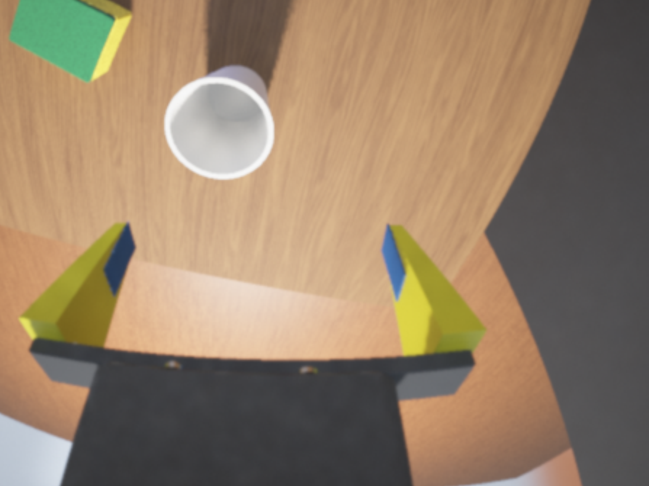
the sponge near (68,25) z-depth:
22 cm.
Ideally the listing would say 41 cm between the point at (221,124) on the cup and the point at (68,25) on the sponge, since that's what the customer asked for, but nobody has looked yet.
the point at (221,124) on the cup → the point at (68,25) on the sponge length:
16.4 cm.
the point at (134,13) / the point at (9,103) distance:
18.9 cm.
